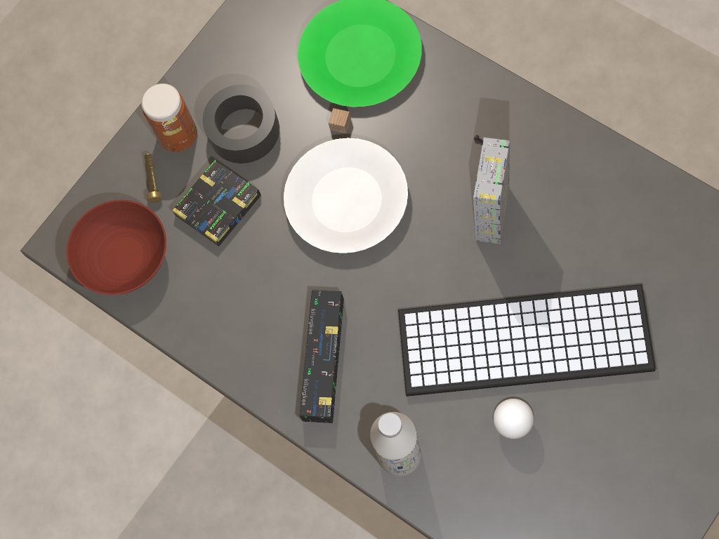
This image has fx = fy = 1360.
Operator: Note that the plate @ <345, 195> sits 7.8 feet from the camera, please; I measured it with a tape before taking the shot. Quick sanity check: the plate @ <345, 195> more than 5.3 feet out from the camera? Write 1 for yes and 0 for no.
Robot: 1
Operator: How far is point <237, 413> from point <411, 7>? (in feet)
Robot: 3.8
